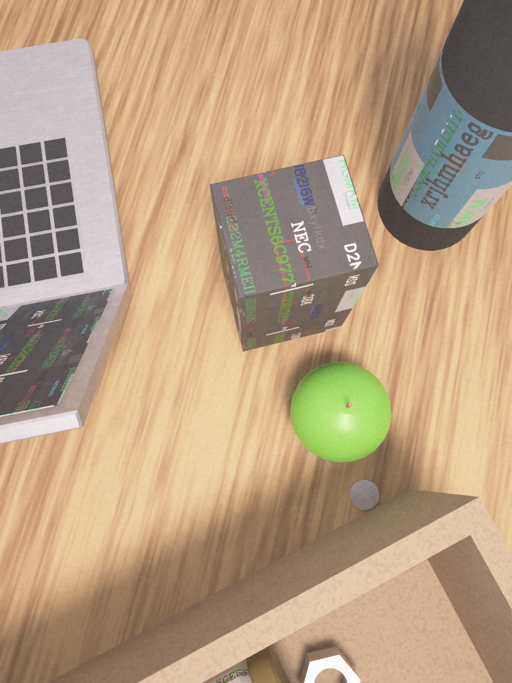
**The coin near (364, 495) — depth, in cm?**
37.8 centimetres

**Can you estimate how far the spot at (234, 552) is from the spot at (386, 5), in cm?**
45.5 centimetres

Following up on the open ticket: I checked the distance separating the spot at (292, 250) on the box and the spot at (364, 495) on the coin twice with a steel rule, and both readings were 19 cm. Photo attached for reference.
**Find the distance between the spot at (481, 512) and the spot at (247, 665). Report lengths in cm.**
16.6 centimetres

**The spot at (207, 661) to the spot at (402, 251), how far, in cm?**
30.8 centimetres

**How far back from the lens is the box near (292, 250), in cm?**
28.8 centimetres

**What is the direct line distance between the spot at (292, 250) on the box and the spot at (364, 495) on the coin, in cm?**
19 centimetres

